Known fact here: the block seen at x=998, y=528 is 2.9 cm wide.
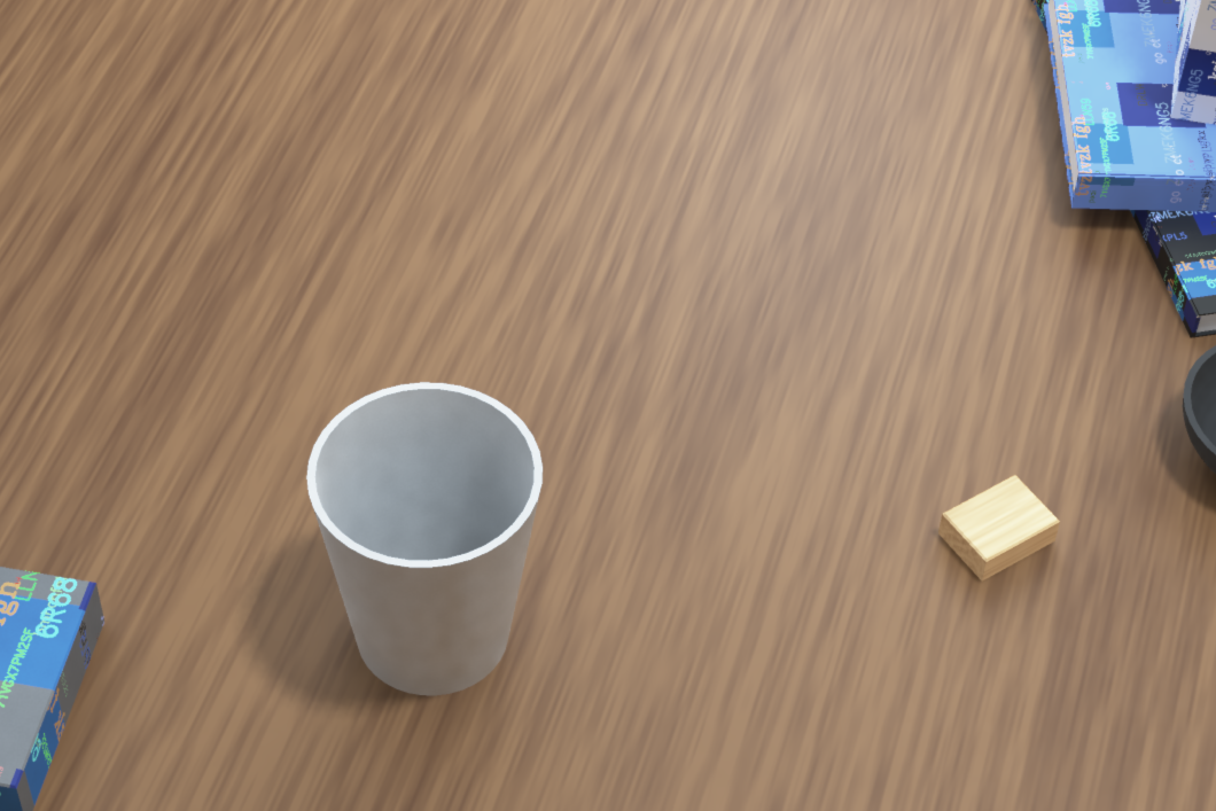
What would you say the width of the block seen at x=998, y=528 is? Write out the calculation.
Actual size = 2.9 cm (from the question)
Answer: 2.9 cm
